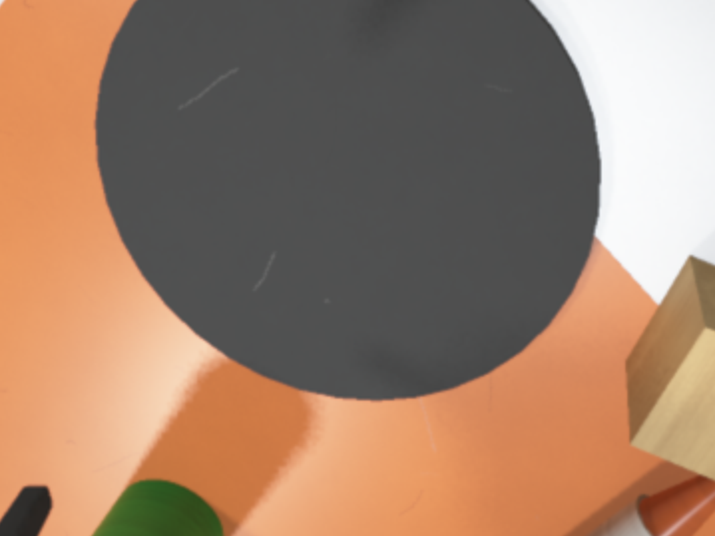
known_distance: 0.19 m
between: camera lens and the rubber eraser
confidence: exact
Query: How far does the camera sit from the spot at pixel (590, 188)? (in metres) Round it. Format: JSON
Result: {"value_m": 0.16}
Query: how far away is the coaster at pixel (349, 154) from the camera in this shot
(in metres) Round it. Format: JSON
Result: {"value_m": 0.17}
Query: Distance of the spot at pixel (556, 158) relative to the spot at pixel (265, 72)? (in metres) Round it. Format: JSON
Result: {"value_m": 0.06}
